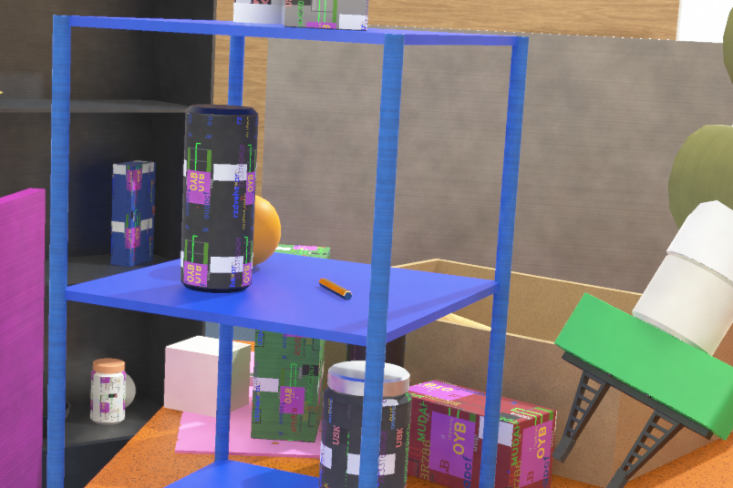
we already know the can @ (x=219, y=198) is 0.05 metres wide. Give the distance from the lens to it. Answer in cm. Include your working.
Actual size ≈ 5.0 cm, as given
Endpoints: (183, 197), (254, 200)
Size in the image = √((254 − 183)² + (200 − 197)²) = 71 px
Focal length ≈ 1450 px
Distance from the camera = focal length × actual size / size in the image = 1450 × 5.0 / 71 = 102.1 cm
